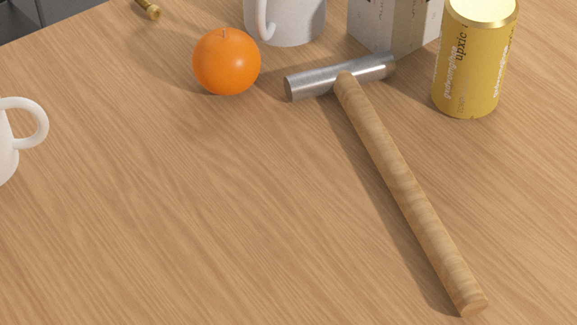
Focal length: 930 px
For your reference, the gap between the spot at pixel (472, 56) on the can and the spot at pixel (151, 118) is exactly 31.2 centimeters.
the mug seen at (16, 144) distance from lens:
85.3 centimeters
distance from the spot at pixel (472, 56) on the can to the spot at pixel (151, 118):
31.2 centimeters
